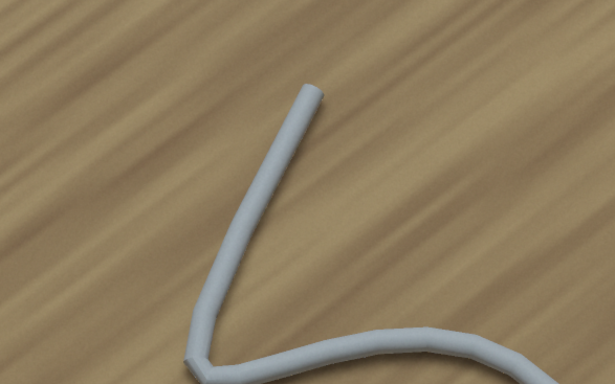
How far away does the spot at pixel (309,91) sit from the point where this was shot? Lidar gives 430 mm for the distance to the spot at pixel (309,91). 430 mm
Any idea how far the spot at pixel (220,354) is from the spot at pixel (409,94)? 54 mm
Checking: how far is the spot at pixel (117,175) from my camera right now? 429 mm
